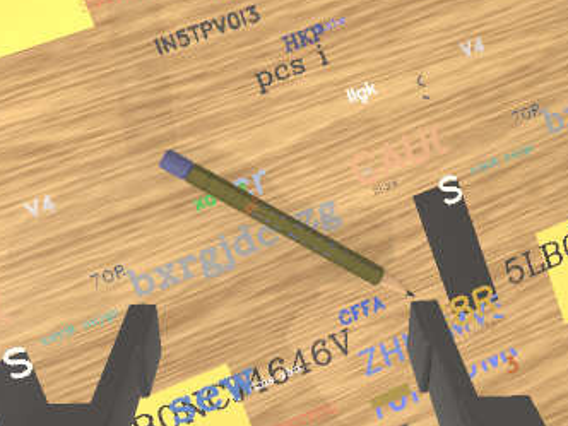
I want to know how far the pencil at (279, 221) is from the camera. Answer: The pencil at (279, 221) sits about 21.1 centimetres away.
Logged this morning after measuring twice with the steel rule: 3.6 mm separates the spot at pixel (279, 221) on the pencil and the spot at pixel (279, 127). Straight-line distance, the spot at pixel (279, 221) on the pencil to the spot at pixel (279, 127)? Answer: Roughly 3.6 centimetres. The 3.6 mm figure must have the wrong number or unit.
